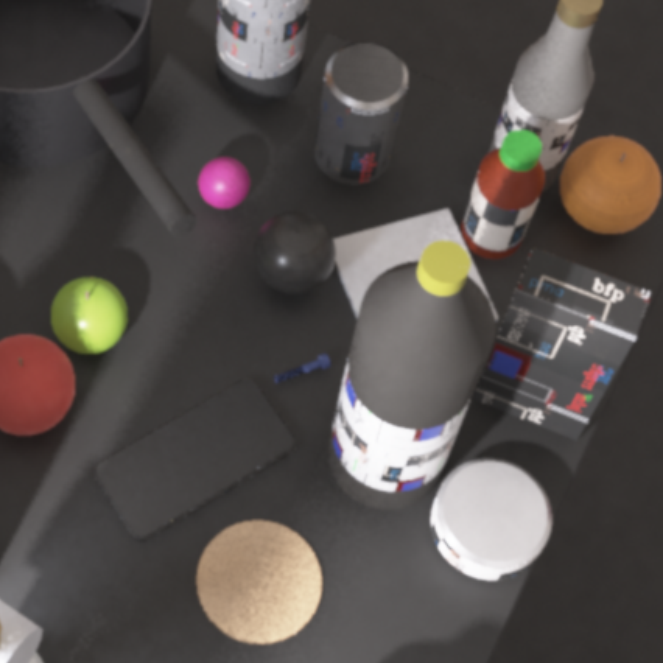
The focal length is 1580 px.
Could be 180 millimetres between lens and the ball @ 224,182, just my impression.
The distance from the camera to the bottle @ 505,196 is 1231 millimetres.
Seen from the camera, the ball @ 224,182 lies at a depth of 1300 millimetres.
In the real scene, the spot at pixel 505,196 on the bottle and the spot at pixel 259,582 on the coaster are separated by 352 millimetres, point to point.
